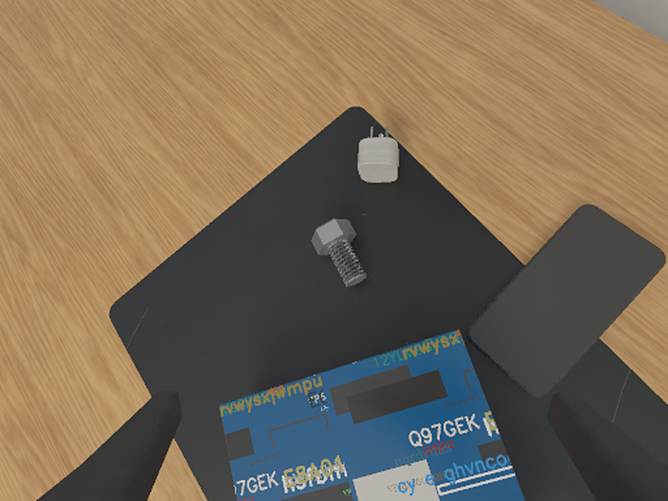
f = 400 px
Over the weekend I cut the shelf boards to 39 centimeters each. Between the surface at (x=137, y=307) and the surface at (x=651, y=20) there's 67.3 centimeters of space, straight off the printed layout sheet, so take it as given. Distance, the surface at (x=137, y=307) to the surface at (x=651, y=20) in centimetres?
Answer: 67.3 centimeters
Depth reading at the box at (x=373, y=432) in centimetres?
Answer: about 28 centimeters
